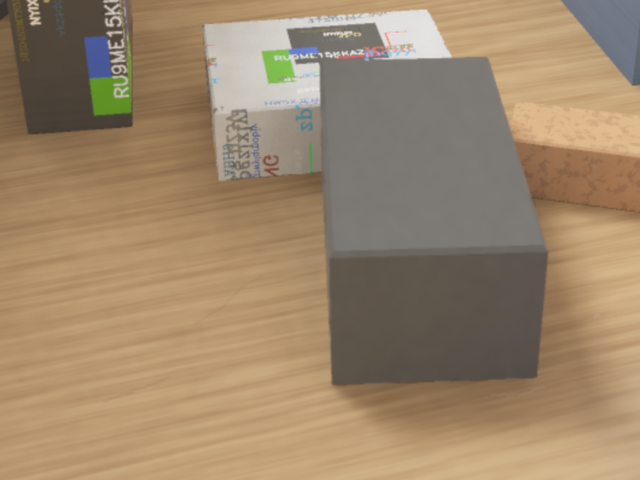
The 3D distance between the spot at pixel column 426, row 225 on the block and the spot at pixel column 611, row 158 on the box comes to 101 mm.
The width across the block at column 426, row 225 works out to 55 mm.
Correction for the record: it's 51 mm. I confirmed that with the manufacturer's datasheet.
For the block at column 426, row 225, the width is 51 mm.
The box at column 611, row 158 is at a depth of 376 mm.
